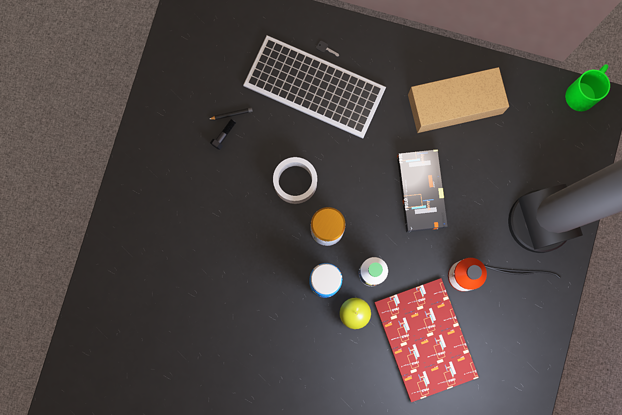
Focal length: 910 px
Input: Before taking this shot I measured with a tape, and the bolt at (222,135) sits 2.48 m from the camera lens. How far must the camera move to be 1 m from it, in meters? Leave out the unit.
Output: 1.48
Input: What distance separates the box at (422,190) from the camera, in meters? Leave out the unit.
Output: 2.44
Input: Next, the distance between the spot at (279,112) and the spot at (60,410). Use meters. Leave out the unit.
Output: 0.99
